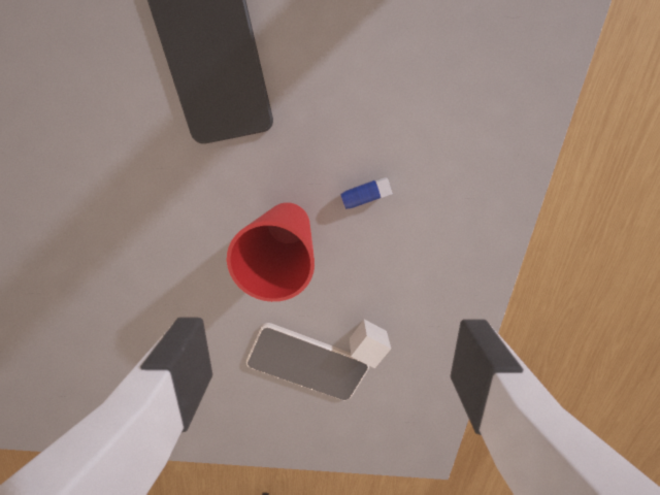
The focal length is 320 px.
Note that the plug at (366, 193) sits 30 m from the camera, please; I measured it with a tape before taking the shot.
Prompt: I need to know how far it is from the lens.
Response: About 30 centimeters, going by the photo. Is 30 m a typo?

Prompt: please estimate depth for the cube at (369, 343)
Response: 34.6 centimeters

